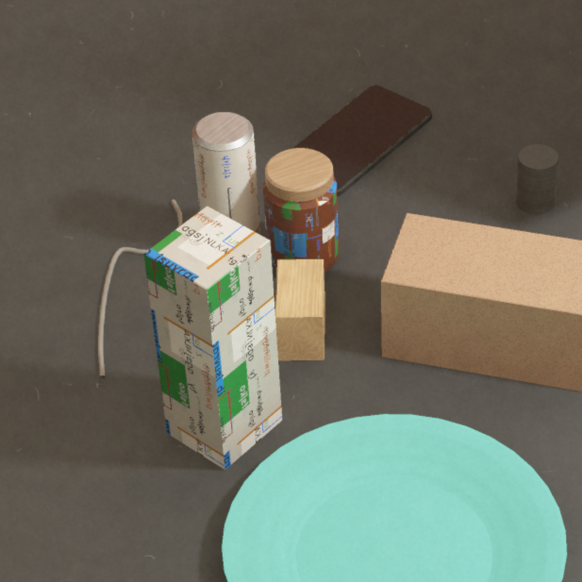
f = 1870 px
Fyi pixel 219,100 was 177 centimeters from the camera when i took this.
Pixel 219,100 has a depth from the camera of 177 centimeters.
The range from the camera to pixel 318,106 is 176 centimeters.
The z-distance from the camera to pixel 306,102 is 176 centimeters.
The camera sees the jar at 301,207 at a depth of 152 centimeters.
